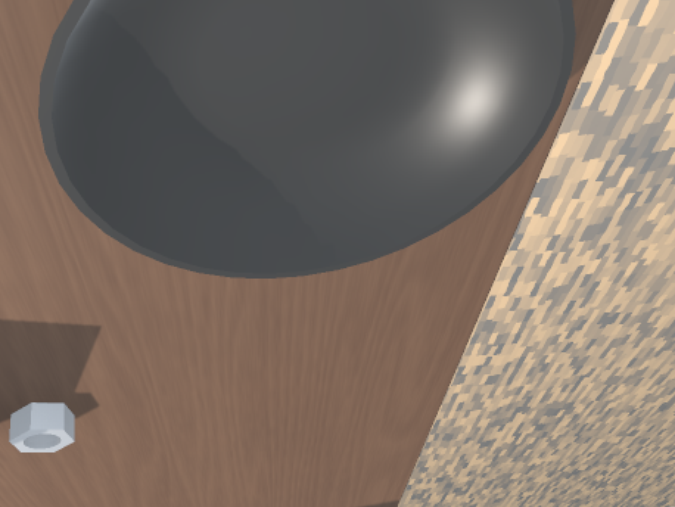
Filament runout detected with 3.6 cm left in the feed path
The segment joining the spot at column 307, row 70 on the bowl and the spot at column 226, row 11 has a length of 3 cm.
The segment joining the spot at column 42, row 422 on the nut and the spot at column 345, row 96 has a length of 22 cm.
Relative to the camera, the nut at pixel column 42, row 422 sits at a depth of 33 cm.
